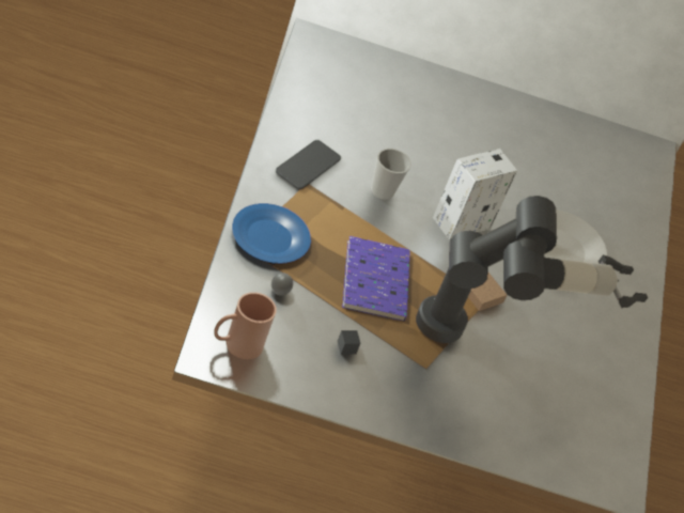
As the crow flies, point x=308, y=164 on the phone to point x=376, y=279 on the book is 32 cm.
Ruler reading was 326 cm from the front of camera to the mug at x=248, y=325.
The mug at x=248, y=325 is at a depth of 326 cm.
